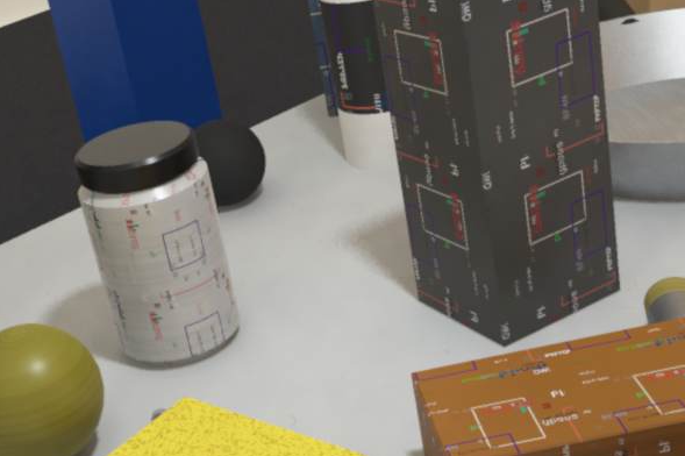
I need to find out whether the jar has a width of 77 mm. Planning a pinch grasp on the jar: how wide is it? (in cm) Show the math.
Distance from the camera ≈ 60.0 cm
Endpoints: (95, 259), (219, 228)
Size in pixels = √((219 − 95)² + (259 − 228)²) = 128 px
Focal length ≈ 1190 px
Real size = distance from the camera × size in pixels ÷ focal length = 60.0 × 128 ÷ 1190 = 6.5 cm
